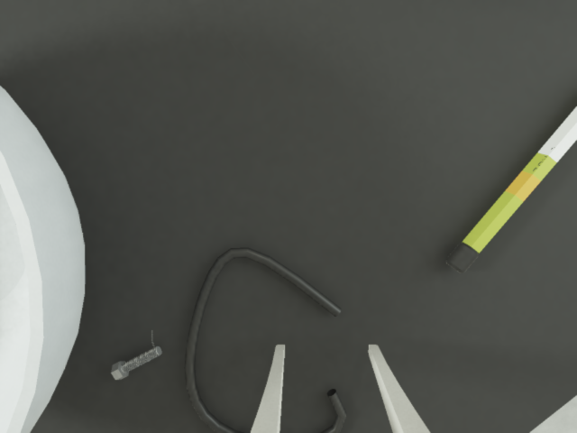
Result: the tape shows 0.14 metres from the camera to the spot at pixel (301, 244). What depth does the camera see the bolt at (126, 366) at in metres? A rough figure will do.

0.14

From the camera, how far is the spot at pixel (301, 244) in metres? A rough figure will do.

0.14

